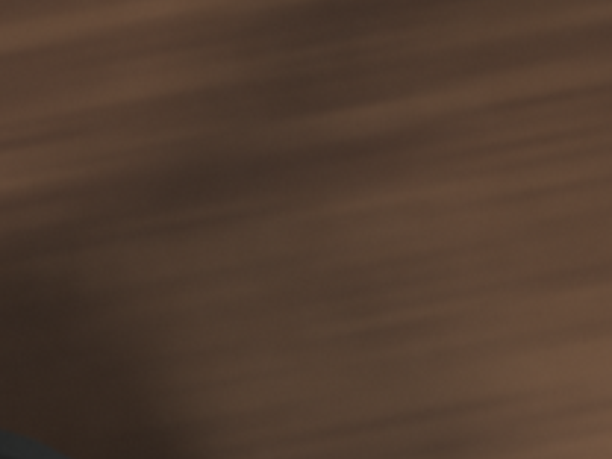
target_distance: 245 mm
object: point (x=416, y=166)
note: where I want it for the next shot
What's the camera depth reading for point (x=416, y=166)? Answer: The distance from the camera to point (x=416, y=166) is 198 mm.
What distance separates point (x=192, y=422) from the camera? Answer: Point (x=192, y=422) sits 188 mm from the camera.
